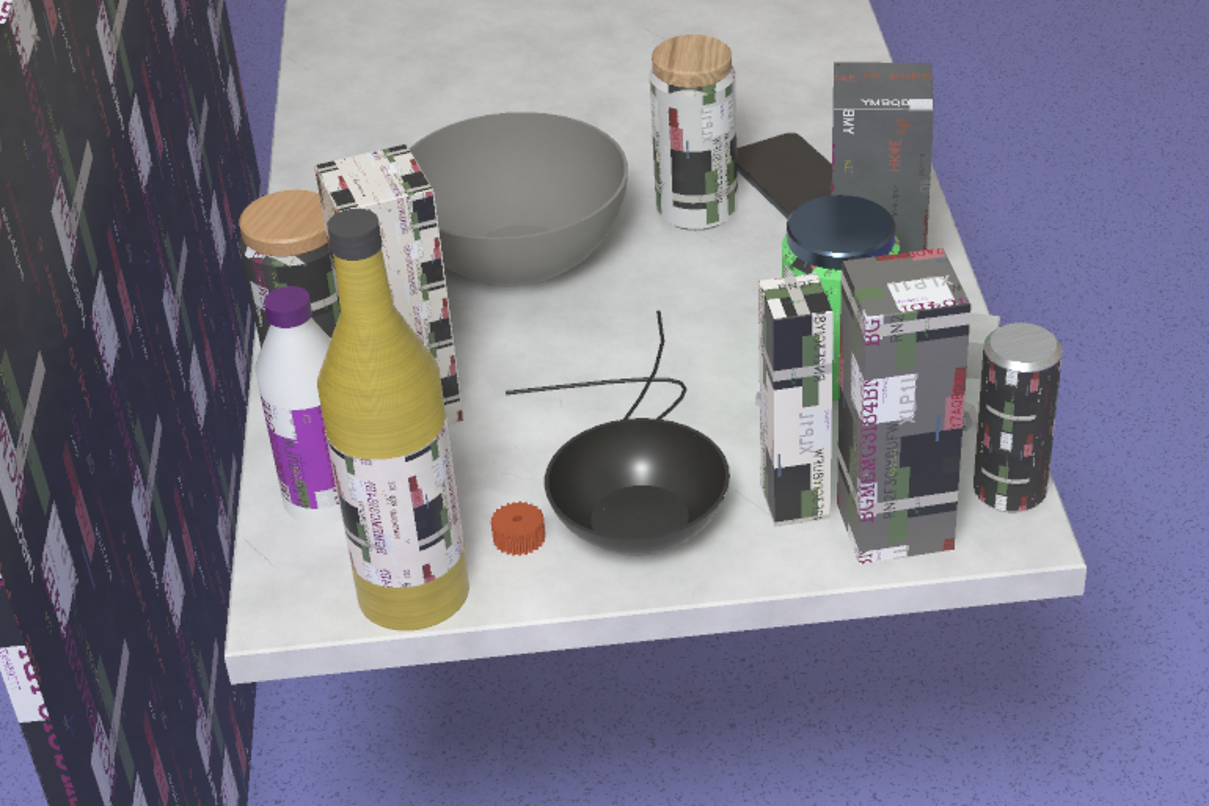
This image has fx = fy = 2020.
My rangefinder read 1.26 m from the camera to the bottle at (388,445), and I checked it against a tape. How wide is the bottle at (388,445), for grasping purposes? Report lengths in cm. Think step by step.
Depth ≈ 126.0 cm (your figure)
Endpoints: (325, 429), (443, 409)
Size in pixels = sqrt((443 - 325)^2 + (429 - 409)^2) = 120 px
Physical size = depth * size in pixels / focal length = 126.0 * 120 / 2020 = 7.5 cm
